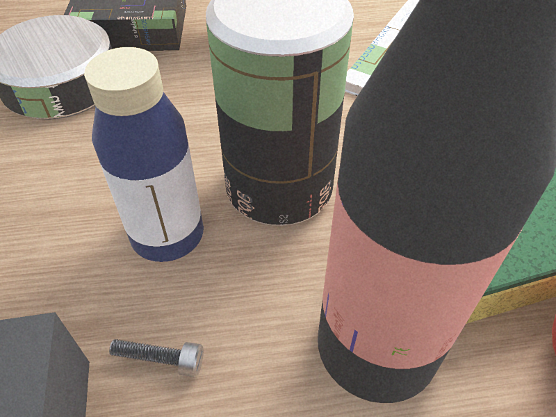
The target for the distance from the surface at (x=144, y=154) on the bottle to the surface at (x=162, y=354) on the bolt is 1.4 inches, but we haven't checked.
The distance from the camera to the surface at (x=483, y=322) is 10.4 inches.
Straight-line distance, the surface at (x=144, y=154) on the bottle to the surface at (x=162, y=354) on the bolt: 3.7 inches.
